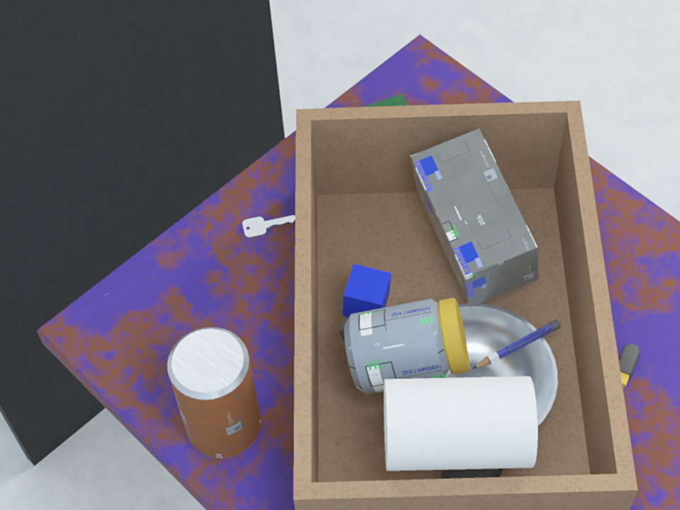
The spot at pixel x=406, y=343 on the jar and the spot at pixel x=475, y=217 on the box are 5 inches apart.
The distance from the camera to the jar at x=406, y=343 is 41 inches.
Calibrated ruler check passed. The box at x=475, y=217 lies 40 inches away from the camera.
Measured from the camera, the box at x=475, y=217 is 40 inches away.
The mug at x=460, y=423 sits 34 inches from the camera.
